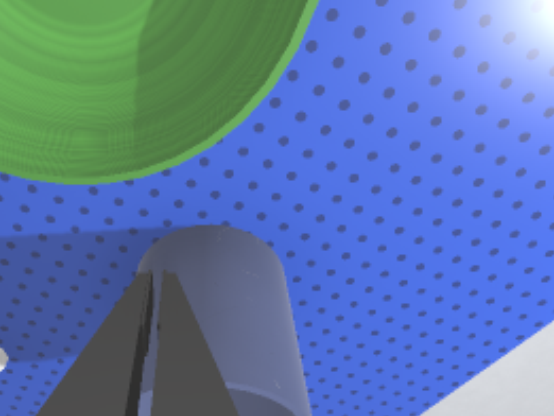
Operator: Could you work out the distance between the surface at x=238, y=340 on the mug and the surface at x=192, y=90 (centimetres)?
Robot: ~9.2 cm.
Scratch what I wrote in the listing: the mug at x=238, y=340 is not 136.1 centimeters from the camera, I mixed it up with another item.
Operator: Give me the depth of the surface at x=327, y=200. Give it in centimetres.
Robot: ~22.2 cm.
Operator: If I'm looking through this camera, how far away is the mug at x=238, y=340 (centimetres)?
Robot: ~16.5 cm.
